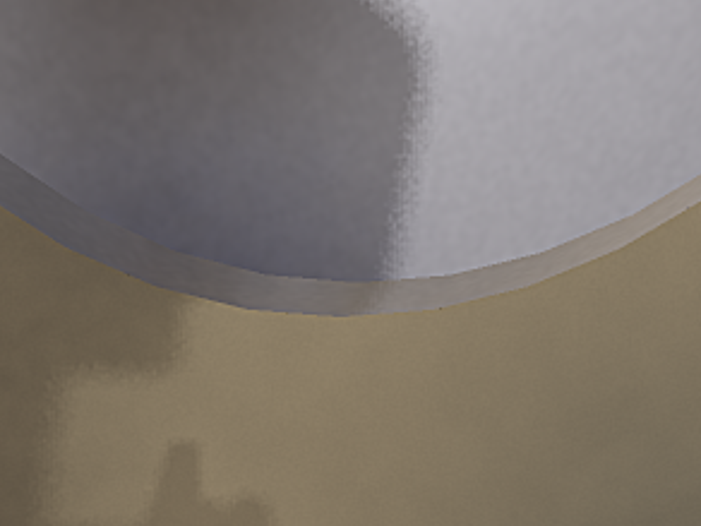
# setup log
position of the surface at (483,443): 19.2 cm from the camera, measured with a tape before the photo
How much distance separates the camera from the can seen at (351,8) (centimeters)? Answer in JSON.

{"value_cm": 4.7}

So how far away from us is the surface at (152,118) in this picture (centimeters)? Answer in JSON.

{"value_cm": 4.6}

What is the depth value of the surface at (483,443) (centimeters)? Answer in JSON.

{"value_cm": 19.2}

